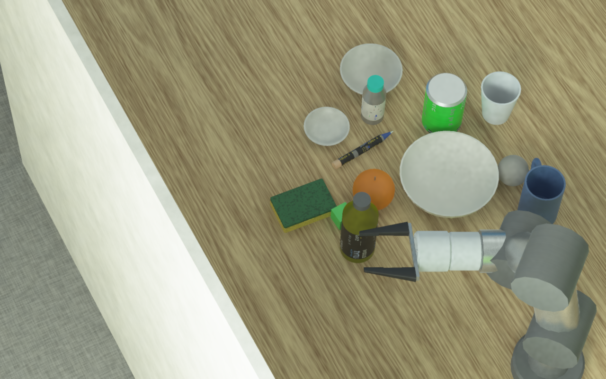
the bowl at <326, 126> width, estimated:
0.08 metres
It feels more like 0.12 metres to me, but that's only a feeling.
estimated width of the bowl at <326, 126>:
0.08 metres
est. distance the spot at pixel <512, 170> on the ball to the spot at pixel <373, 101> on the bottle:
0.28 metres
